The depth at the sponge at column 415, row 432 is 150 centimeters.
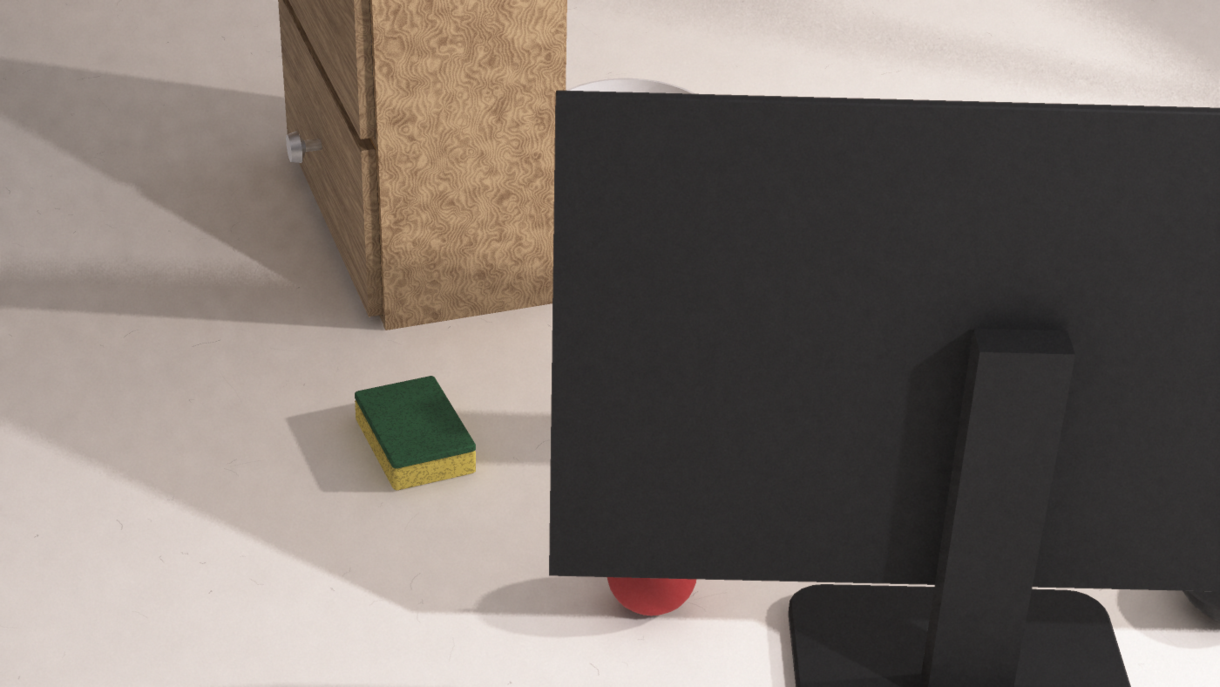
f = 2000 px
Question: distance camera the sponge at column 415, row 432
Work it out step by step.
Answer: Depth ≈ 150.0 cm (given)
Answer: 150.0 cm
